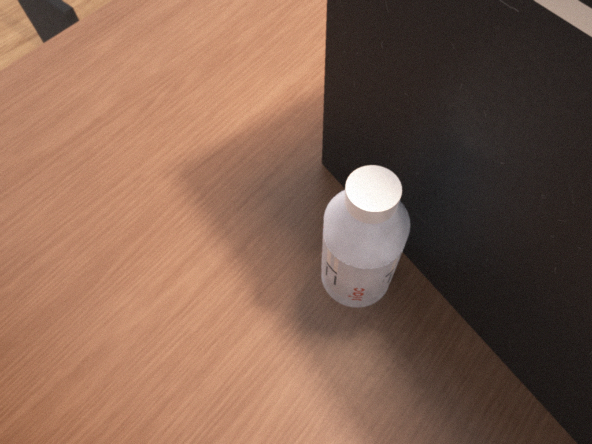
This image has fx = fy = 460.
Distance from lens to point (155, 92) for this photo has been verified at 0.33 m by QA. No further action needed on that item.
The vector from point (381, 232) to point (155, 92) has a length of 0.22 m.
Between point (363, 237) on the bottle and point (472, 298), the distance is 0.07 m.
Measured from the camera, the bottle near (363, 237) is 0.19 m away.
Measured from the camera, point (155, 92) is 0.33 m away.
